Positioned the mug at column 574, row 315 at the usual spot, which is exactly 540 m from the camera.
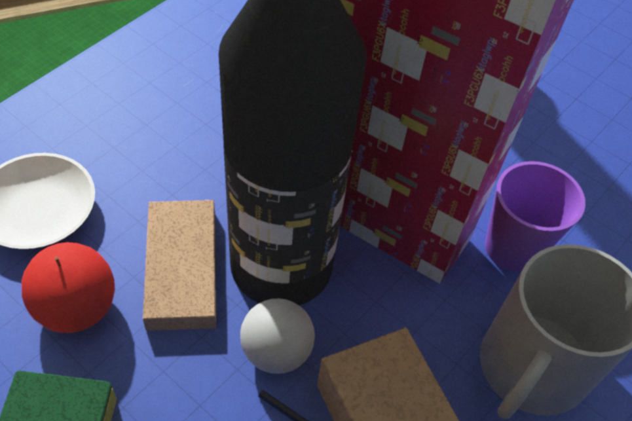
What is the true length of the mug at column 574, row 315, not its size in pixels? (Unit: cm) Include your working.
540 m can't be right, so I'll go by the picture.
Distance from the camera ≈ 53.7 cm
Endpoints: (495, 392), (621, 263)
Span in the image = sqrt((621 - 495)^2 + (392 - 263)^2) = 180 px
Focal length ≈ 730 px
True span = distance from the camera * span in the image / focal length = 53.7 * 180 / 730 = 13.2 cm
